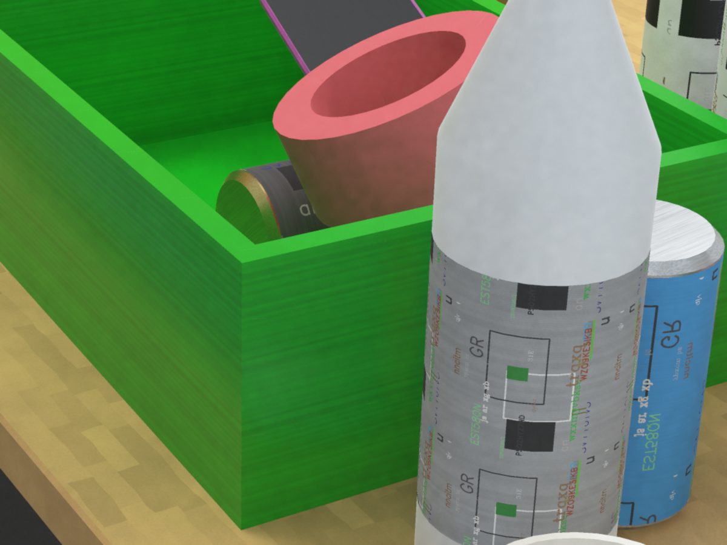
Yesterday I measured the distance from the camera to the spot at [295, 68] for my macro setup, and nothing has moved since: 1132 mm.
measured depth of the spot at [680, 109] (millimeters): 852
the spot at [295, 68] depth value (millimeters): 1132
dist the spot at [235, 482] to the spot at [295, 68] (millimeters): 442
